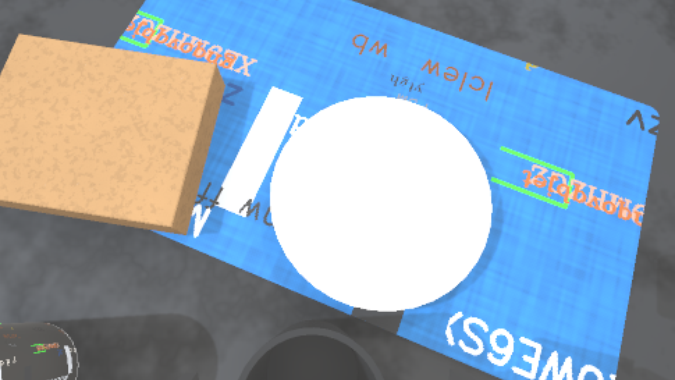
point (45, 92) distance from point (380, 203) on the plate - 25.9 centimeters.
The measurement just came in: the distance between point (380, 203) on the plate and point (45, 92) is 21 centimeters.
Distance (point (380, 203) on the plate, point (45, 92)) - 21 centimeters.
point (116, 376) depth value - 20.5 centimeters.
